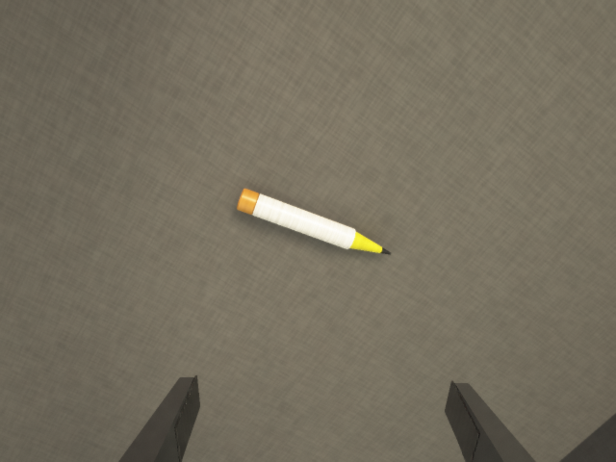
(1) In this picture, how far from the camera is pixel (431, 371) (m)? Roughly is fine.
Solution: approx. 0.35 m
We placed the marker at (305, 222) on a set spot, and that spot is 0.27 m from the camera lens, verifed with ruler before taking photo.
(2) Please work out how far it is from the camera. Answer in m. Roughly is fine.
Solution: 0.27 m
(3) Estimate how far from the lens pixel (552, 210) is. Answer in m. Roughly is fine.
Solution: approx. 0.29 m
